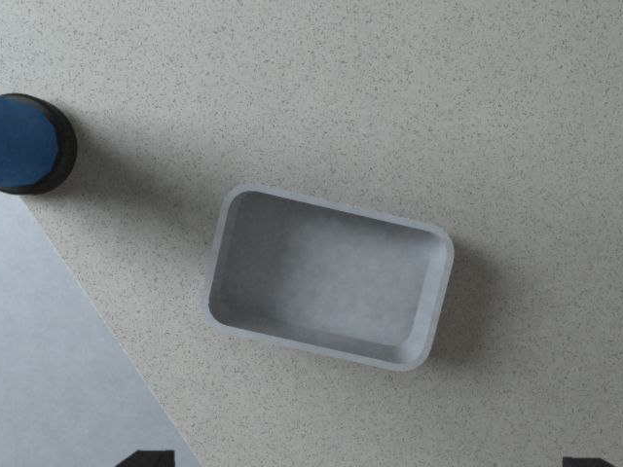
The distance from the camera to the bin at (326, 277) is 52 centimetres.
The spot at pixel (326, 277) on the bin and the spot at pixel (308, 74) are 21.4 centimetres apart.
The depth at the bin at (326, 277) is 52 centimetres.
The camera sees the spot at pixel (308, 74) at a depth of 50.7 centimetres.
